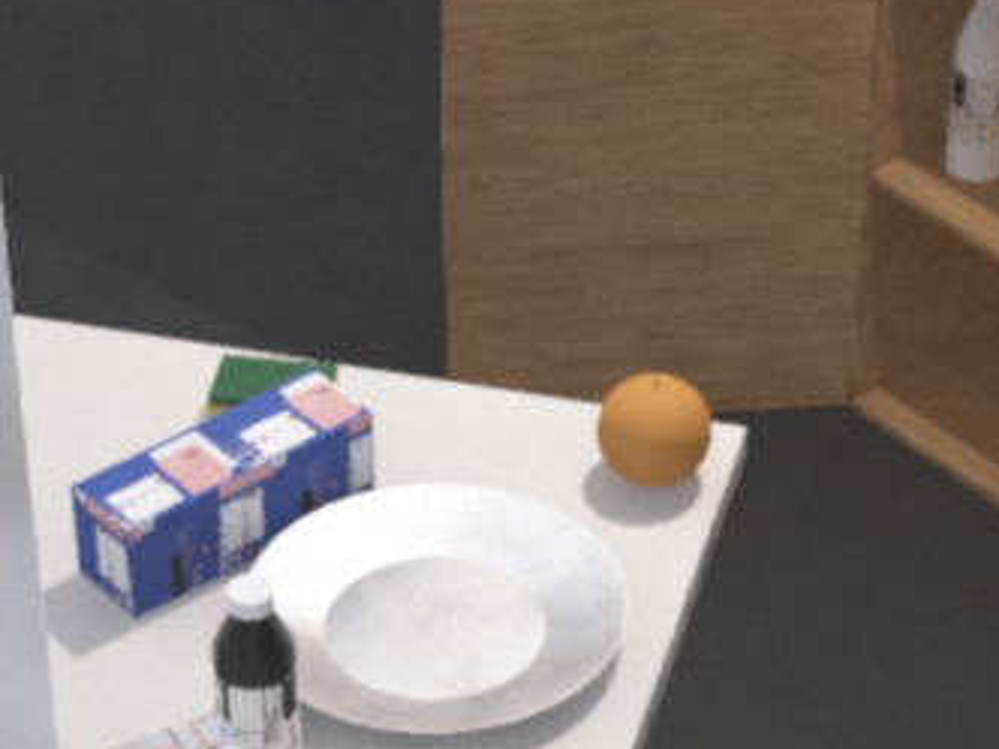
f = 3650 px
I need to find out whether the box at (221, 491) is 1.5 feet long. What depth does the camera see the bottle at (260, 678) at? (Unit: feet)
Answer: I'd say 7.5 feet.
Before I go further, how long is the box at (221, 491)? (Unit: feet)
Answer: Estimated 0.7 feet.
